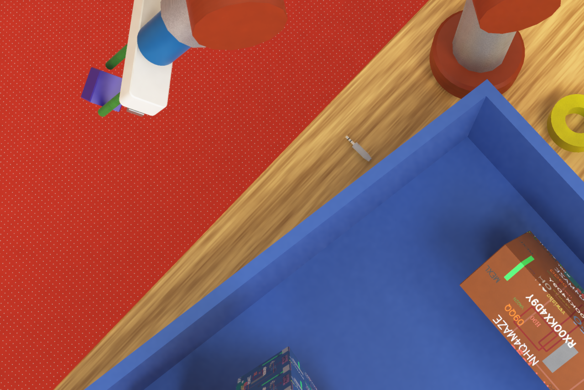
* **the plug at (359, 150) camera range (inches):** 43
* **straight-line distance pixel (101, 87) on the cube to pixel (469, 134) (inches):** 16
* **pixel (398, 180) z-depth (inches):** 41
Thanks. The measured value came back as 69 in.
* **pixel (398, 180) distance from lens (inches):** 69
